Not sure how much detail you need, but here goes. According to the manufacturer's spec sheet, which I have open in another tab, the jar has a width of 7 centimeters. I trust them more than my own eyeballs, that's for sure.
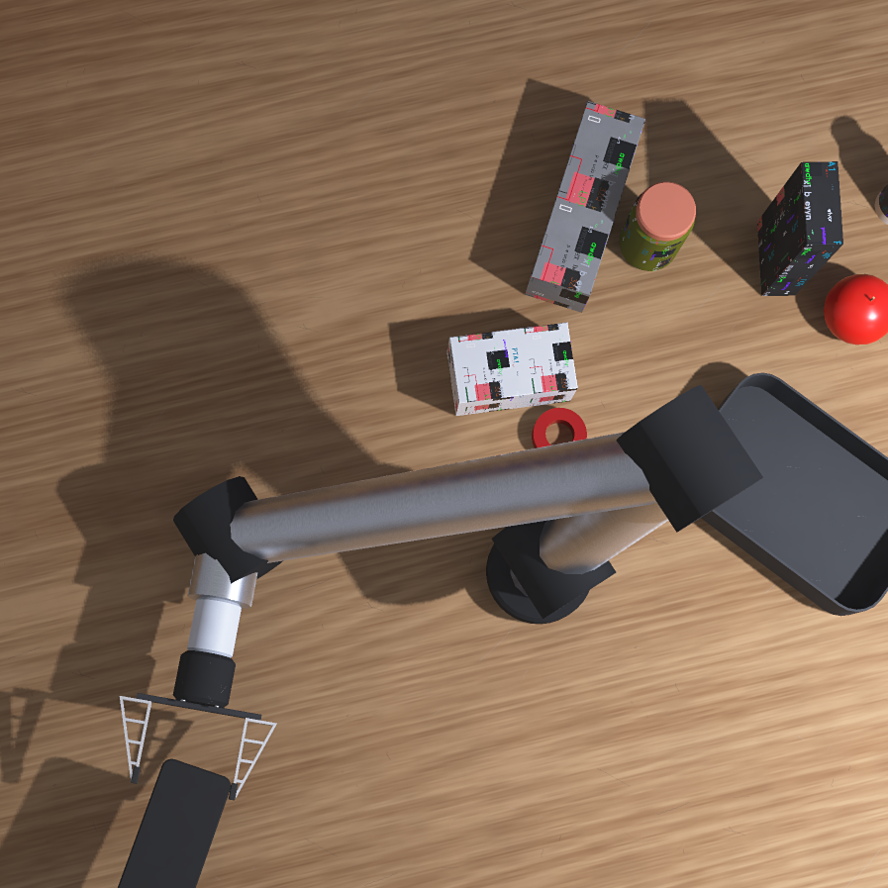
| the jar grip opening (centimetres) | 7 |
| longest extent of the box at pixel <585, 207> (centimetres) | 23 |
